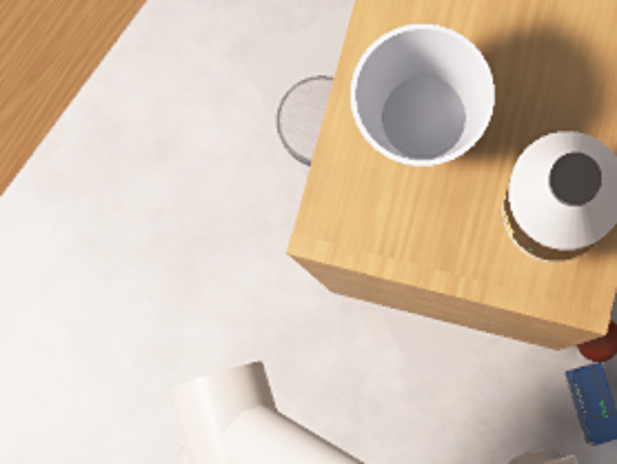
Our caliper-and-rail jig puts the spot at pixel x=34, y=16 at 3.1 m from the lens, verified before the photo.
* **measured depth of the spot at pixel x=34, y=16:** 3.1 m
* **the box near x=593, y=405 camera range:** 2.009 m
